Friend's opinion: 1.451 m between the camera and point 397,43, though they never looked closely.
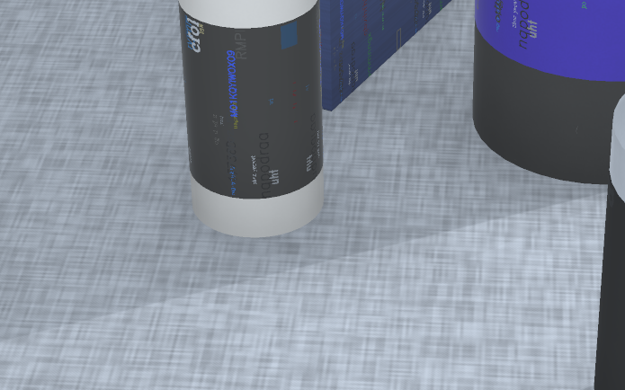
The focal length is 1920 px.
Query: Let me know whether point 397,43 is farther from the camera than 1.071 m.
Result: no
